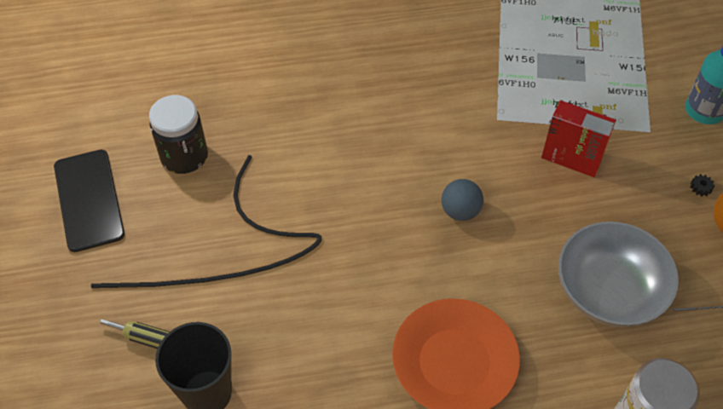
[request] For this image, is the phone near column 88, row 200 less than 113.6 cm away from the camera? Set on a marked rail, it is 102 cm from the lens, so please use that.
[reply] Yes
